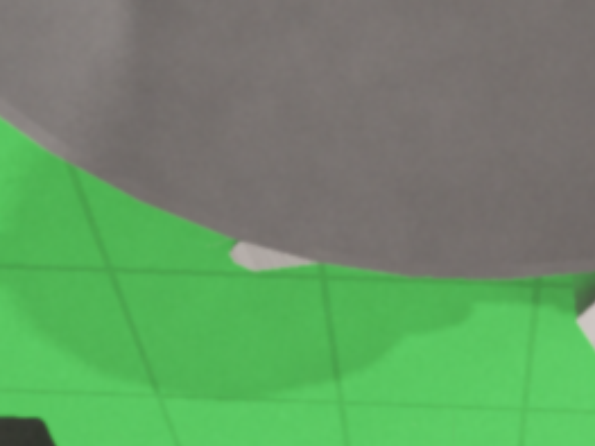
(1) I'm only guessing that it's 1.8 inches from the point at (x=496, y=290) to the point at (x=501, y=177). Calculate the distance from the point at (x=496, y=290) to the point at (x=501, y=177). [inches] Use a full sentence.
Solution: In the real scene, the point at (x=496, y=290) and the point at (x=501, y=177) are separated by 2.1 inches, point to point.
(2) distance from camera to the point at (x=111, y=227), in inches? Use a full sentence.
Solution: The z-distance from the camera to the point at (x=111, y=227) is 6.9 inches.
